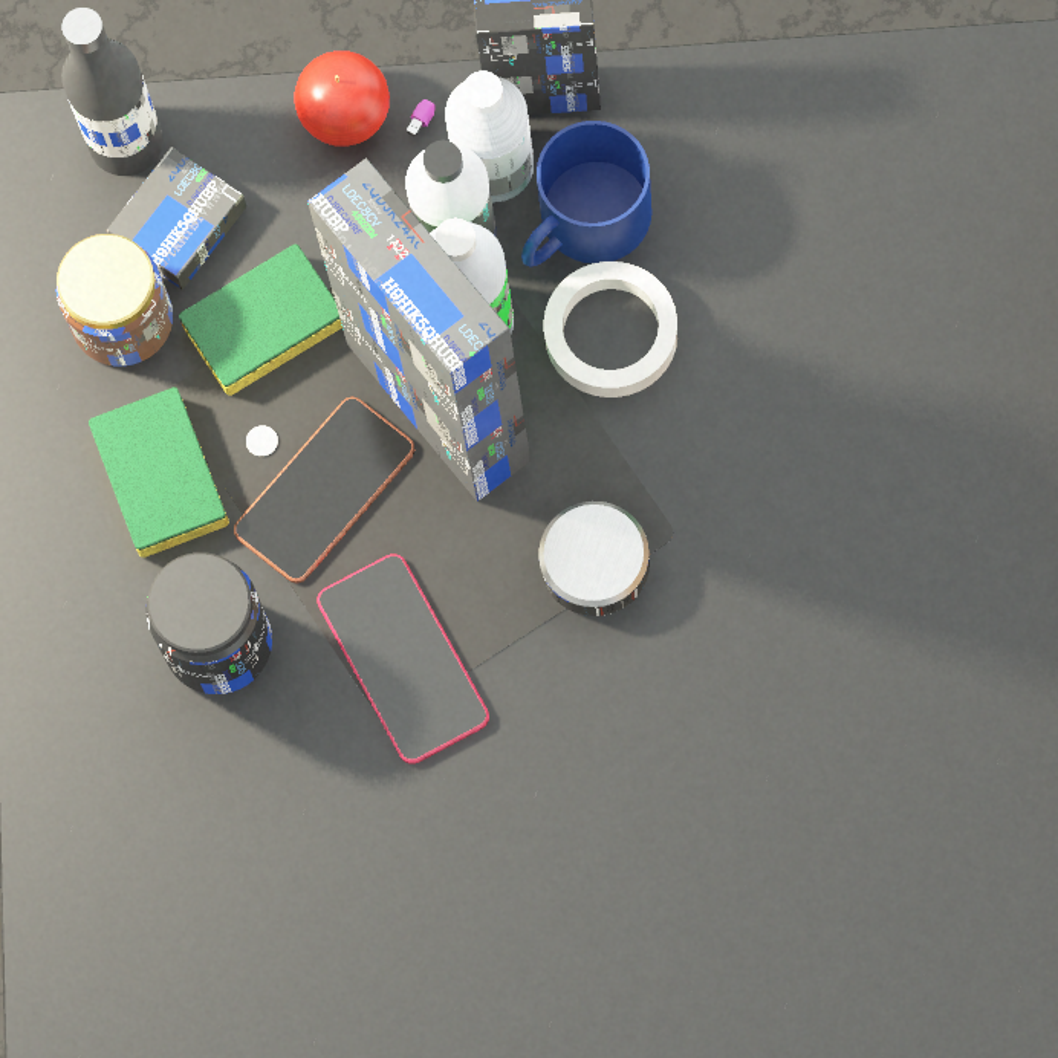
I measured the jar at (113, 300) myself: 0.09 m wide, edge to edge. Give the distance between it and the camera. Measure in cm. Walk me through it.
True size ≈ 9.0 cm (from the question)
Edges: (66, 321), (161, 278)
Apparent size = √((161 - 66)² + (321 - 278)²) = 104 px
Focal length ≈ 4130 px
Distance from the camera = focal length × true size / apparent size = 4130 × 9.0 / 104 = 357.4 cm
